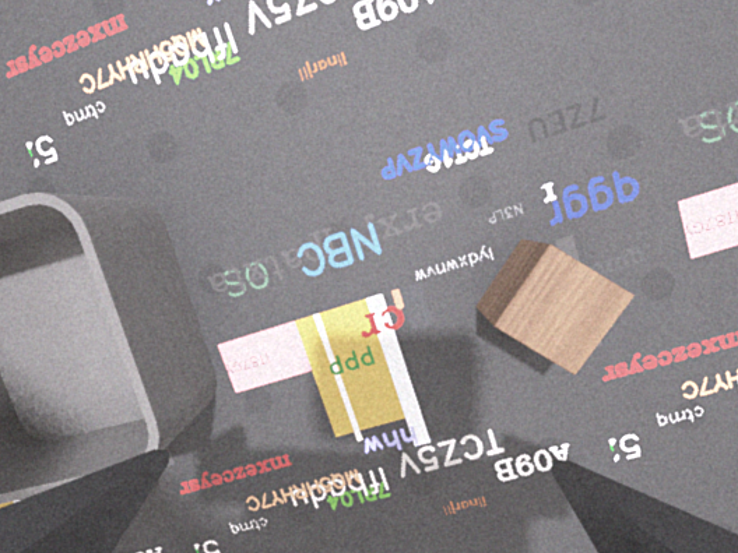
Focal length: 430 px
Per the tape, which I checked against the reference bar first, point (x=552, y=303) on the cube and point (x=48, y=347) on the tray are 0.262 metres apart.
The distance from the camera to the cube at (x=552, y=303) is 0.178 metres.
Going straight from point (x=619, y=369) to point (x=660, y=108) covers 0.128 metres.
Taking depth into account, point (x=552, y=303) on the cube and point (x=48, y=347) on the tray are 0.262 metres apart.
